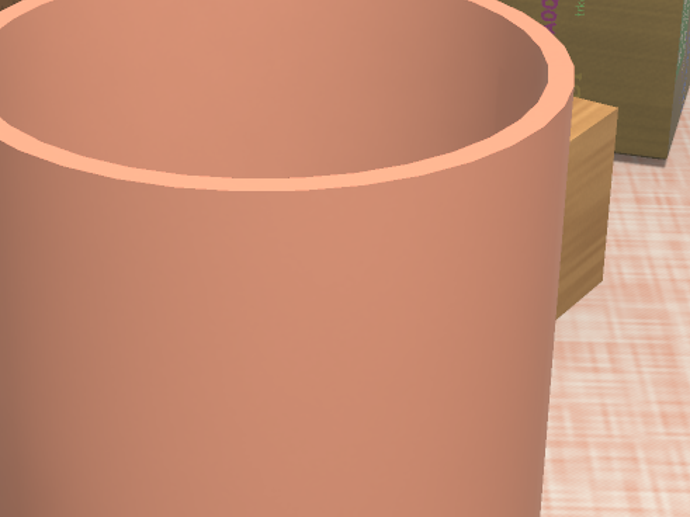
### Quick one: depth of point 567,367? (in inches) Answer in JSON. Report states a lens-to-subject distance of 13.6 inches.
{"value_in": 13.6}

